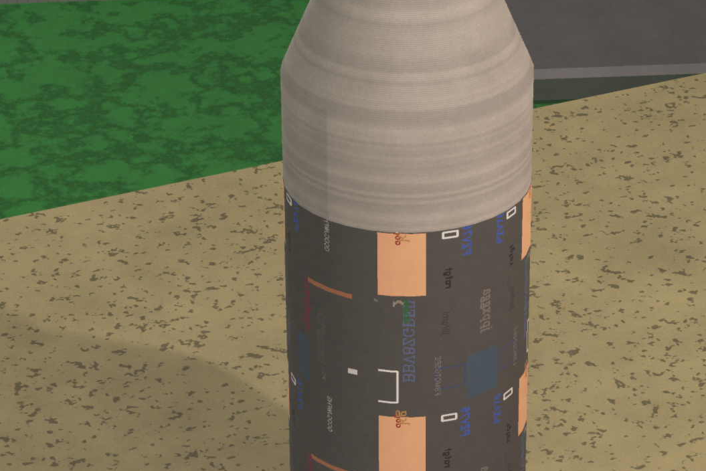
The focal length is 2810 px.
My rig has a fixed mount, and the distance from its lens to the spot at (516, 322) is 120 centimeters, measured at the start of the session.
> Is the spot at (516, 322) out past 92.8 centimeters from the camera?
Yes
